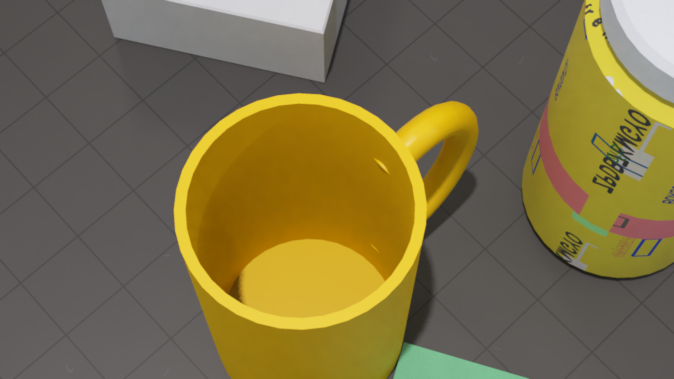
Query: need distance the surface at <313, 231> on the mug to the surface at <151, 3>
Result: 0.099 m
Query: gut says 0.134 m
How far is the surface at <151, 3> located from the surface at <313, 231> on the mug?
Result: 0.099 m
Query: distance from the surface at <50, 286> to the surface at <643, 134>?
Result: 0.215 m
